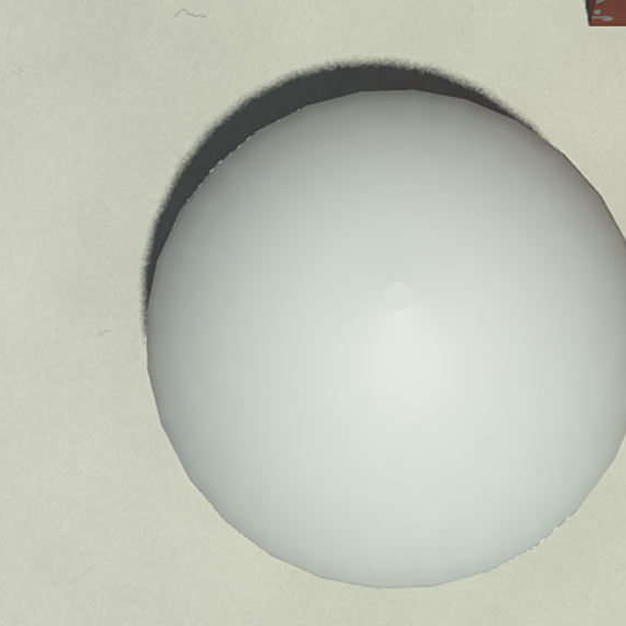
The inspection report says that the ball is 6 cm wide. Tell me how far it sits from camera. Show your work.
True span = 6.0 cm (as stated)
Edges: (194, 192), (595, 484)
Span in the image = √((595 − 194)² + (484 − 192)²) = 496 px
Focal length ≈ 2810 px
Distance = focal length × true span / span in the image = 2810 × 6.0 / 496 = 34.0 cm
